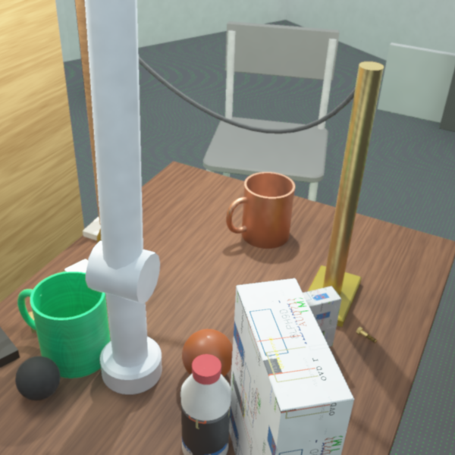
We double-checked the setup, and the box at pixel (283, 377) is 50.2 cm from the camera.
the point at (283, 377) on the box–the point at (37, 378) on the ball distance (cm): 35.4
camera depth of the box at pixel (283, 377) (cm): 50.2
